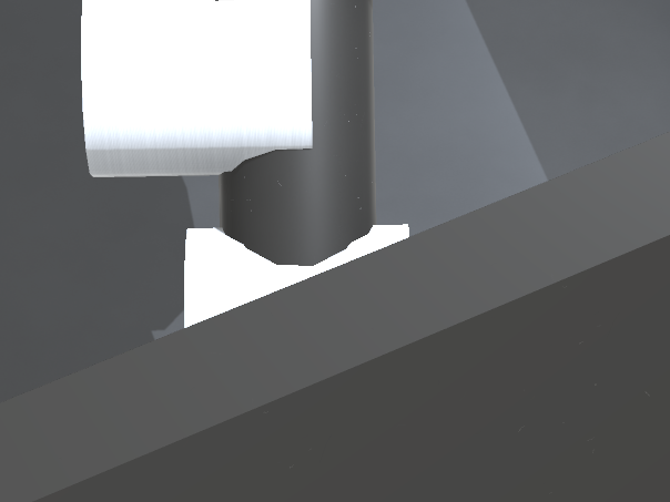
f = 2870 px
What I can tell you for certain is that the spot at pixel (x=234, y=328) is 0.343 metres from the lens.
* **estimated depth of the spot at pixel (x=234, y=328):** 0.343 metres
